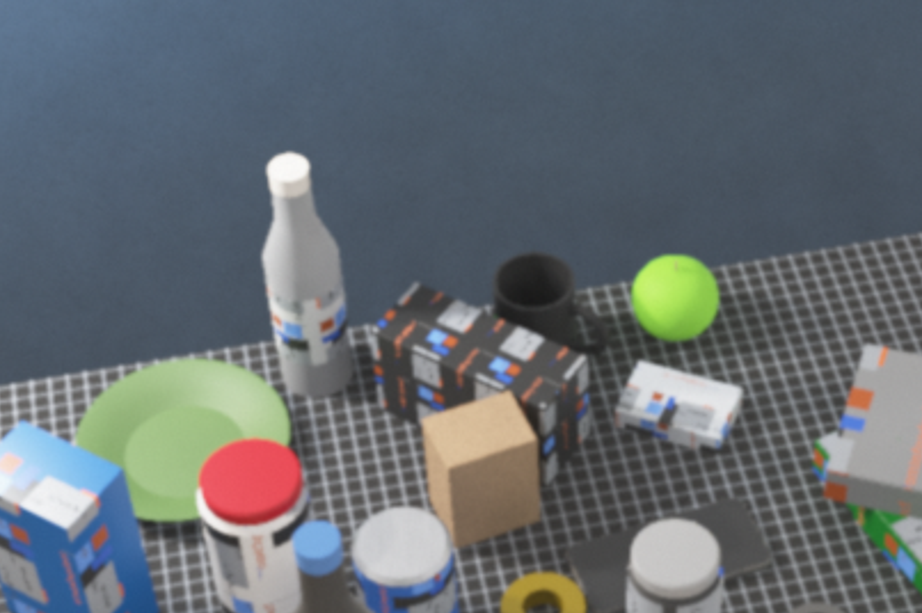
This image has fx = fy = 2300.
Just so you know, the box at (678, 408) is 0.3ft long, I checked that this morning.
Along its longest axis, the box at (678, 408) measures 0.3ft.
